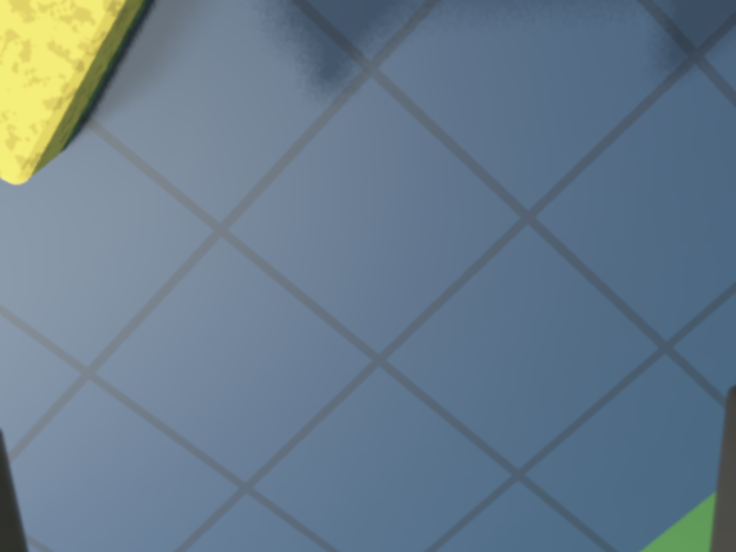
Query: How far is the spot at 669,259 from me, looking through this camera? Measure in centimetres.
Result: ~23.4 cm.
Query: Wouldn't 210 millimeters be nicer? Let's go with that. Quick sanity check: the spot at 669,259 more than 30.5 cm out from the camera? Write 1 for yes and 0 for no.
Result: 0
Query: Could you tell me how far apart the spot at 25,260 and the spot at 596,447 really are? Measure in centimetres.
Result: ~17.6 cm.
